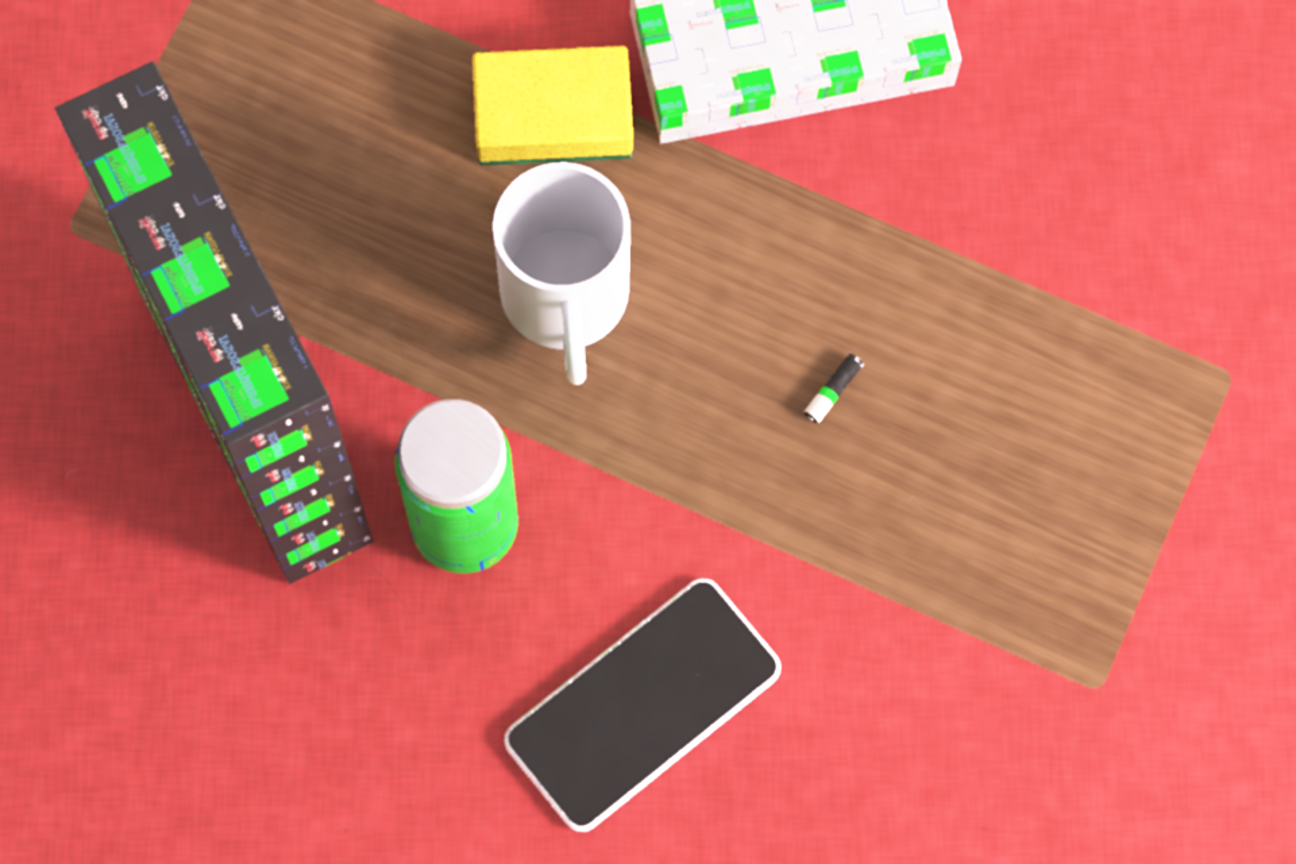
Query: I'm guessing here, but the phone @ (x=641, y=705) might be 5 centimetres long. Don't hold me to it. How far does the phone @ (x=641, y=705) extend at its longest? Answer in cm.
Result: 15 centimetres
